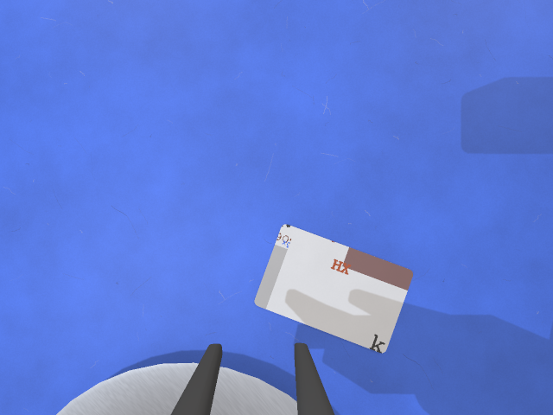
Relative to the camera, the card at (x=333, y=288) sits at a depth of 7.5 in.
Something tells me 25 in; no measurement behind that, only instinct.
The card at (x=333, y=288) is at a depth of 7.5 in.
